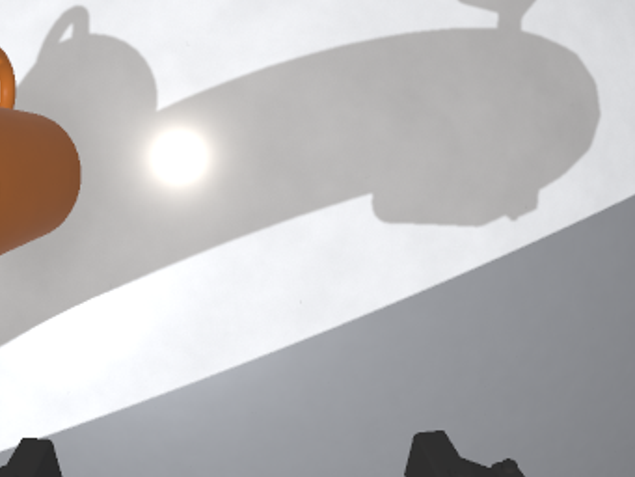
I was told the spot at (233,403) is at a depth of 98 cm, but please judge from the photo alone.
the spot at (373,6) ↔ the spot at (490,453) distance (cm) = 137.9
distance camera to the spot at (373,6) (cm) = 27.2
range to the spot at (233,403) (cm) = 109.8
